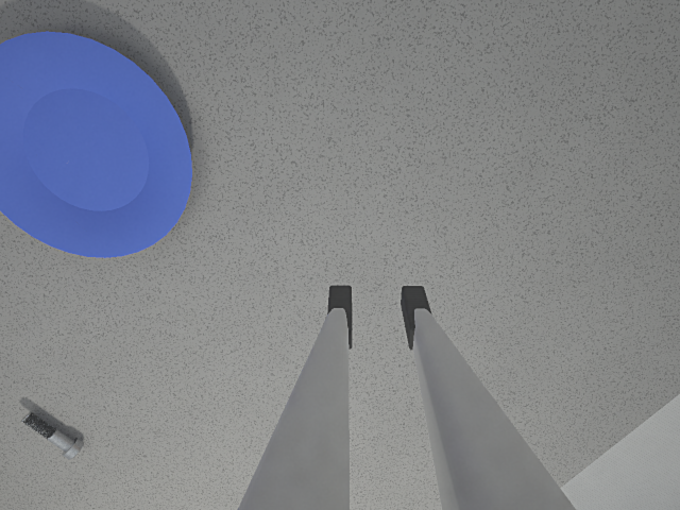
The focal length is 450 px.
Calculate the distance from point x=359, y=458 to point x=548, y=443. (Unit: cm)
19.2

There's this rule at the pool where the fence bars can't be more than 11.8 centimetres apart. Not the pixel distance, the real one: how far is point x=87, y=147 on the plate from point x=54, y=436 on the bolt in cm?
28.6

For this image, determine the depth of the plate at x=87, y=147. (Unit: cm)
32

